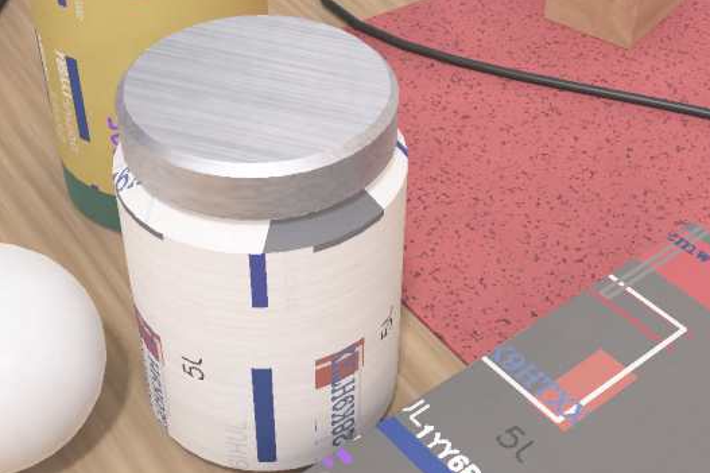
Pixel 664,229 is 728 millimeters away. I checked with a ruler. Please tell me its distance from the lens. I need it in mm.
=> 728 millimeters
